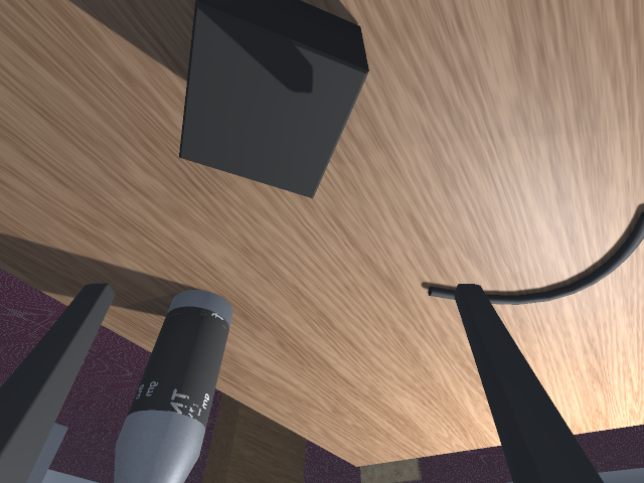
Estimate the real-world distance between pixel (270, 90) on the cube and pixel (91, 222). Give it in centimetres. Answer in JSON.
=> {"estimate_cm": 17.1}
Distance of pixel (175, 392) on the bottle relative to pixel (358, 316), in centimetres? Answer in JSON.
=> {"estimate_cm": 13.8}
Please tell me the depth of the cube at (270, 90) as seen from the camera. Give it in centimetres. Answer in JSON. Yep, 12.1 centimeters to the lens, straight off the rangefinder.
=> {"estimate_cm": 12.1}
